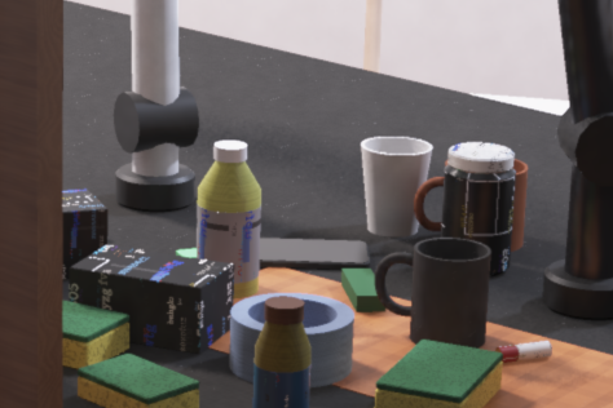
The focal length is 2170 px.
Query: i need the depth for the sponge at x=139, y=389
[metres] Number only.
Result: 1.72
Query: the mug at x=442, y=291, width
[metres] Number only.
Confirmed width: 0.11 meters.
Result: 0.11
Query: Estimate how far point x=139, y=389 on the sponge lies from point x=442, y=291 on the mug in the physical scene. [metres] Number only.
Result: 0.32
